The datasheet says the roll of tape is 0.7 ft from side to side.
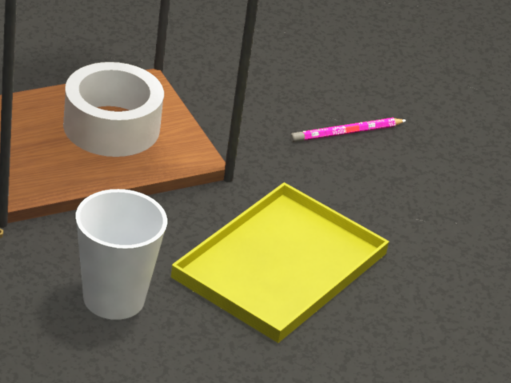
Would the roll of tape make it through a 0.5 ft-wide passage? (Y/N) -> N
